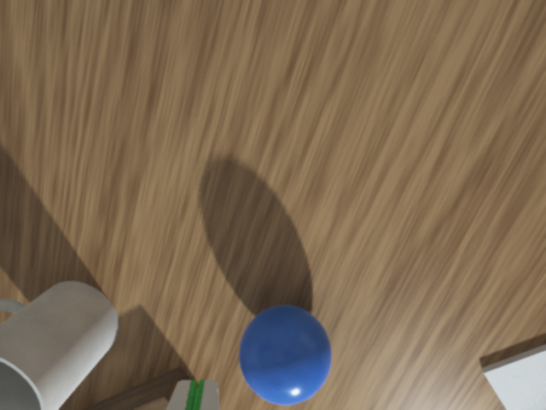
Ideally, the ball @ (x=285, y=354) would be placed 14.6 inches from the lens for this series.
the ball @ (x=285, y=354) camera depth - 9.5 inches.
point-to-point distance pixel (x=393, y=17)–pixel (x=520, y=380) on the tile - 10.7 inches.
